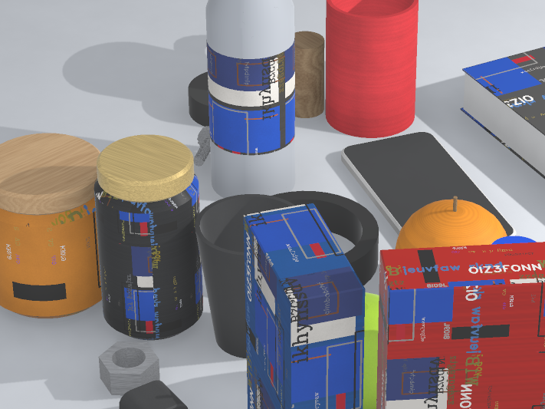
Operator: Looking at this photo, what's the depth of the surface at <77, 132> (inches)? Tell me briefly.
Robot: The camera is 56.7 inches from the surface at <77, 132>.
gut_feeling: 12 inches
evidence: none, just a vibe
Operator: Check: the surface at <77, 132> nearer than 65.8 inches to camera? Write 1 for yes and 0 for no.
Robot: 1
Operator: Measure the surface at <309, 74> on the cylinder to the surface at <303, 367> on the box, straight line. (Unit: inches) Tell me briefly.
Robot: My estimate is 19.2 inches.
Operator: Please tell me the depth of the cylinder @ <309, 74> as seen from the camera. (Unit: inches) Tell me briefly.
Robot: Looks like 56.5 inches.
